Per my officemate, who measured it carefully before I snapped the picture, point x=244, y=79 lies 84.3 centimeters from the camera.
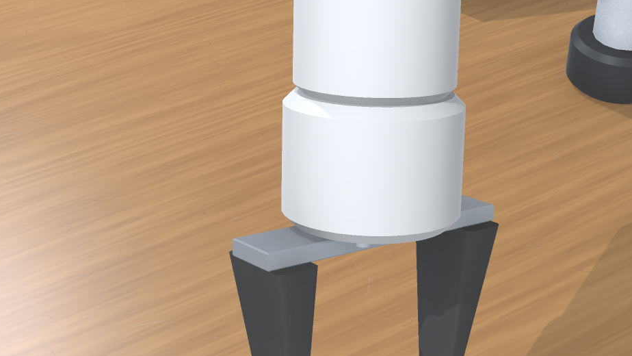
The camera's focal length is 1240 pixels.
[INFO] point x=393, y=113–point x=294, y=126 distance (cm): 3.3
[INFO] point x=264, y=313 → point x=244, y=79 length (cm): 46.7
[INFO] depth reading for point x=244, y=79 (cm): 84.3
